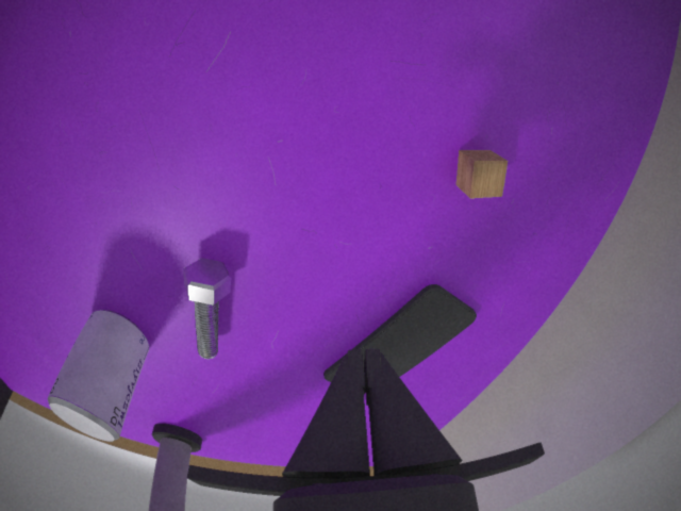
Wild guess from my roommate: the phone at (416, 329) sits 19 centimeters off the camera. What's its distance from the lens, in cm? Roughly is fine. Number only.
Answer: 26
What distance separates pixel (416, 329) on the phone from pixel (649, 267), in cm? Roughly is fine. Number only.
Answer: 35
